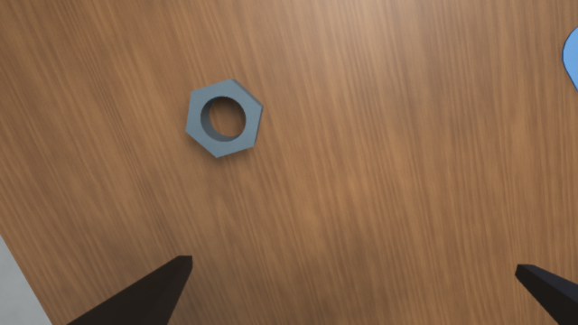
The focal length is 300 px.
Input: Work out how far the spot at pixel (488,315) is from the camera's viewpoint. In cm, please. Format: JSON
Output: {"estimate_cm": 18.7}
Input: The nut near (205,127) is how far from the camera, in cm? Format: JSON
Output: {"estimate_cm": 14.3}
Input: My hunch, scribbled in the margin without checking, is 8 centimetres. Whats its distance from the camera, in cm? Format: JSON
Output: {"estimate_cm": 14.3}
